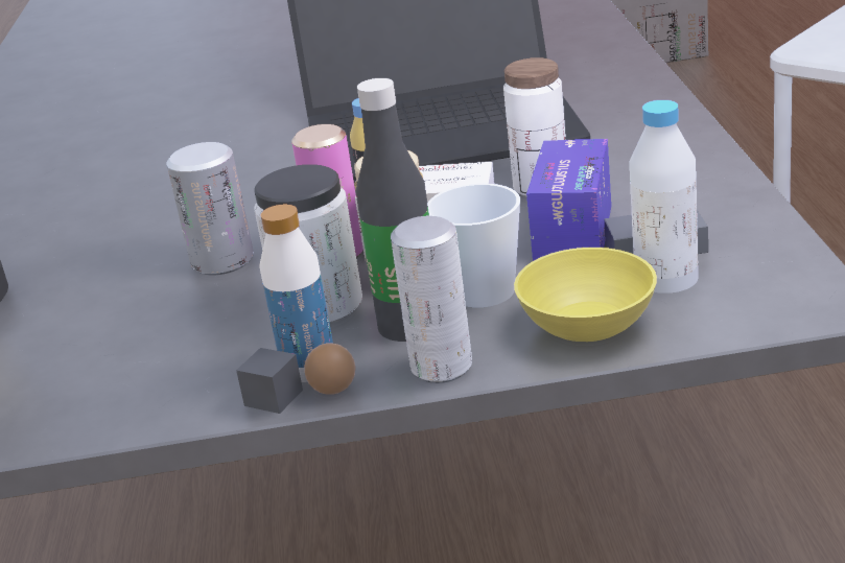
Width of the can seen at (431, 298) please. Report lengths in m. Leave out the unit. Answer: 0.052
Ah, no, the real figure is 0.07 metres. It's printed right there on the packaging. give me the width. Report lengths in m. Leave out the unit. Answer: 0.07
